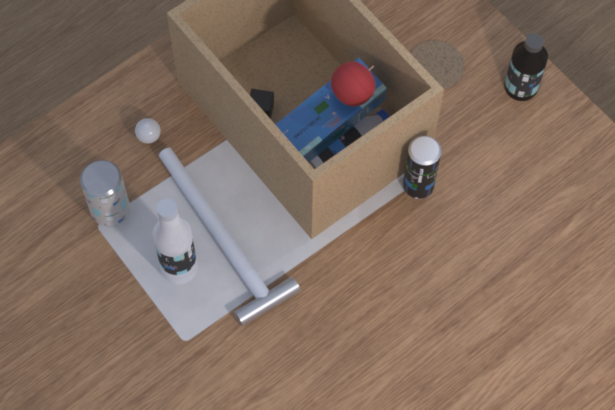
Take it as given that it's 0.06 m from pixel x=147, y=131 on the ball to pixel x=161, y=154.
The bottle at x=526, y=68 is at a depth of 2.99 m.
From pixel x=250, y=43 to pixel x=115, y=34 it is 1.15 m.
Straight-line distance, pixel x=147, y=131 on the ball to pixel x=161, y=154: 0.06 m.
